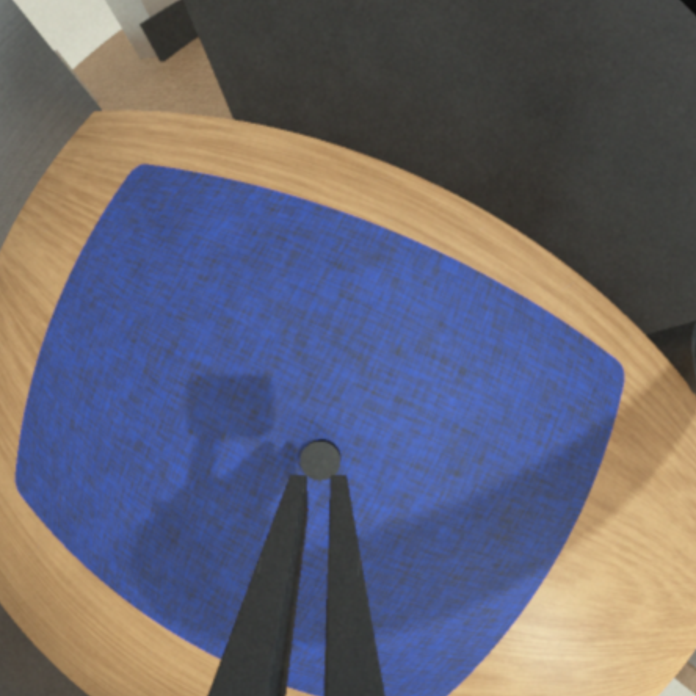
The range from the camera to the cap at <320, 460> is 18.9 centimetres.
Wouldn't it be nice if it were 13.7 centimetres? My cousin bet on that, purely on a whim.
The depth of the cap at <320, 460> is 18.9 centimetres.
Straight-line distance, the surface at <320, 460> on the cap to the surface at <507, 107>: 51.3 centimetres.
